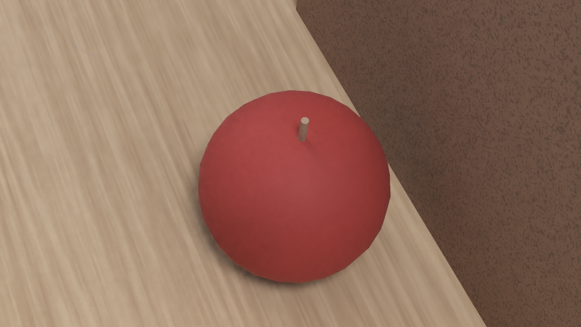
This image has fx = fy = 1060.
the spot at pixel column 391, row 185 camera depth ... 39.4 cm
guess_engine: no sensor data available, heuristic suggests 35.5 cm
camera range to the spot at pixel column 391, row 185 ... 39.4 cm
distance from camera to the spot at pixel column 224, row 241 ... 34.2 cm
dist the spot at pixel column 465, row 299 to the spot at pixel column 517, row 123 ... 9.3 cm
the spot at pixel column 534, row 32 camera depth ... 27.6 cm
